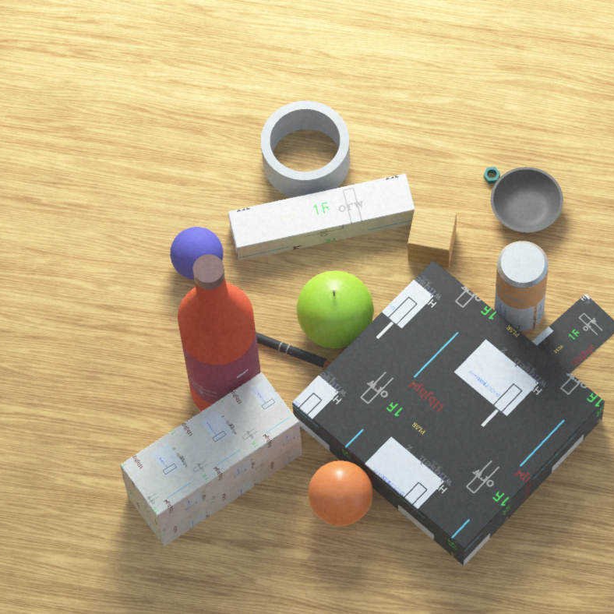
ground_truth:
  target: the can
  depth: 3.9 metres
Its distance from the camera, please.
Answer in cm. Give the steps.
Depth = 390.0 cm (as stated)
Answer: 390.0 cm
